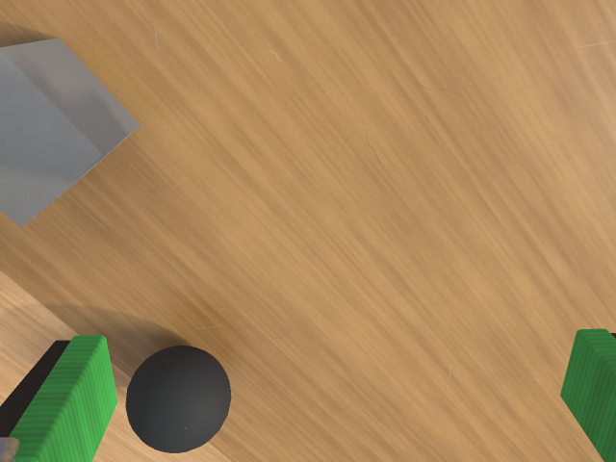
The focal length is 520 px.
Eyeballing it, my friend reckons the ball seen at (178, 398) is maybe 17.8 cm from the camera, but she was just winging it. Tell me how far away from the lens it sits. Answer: about 18.3 cm
